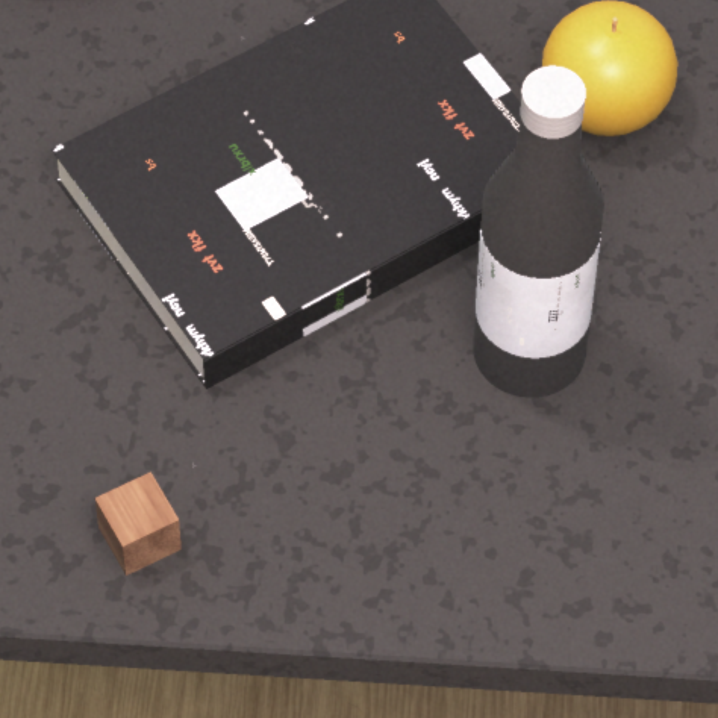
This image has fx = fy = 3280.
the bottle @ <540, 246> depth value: 1.6m
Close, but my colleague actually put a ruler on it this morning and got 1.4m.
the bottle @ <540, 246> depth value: 1.4m
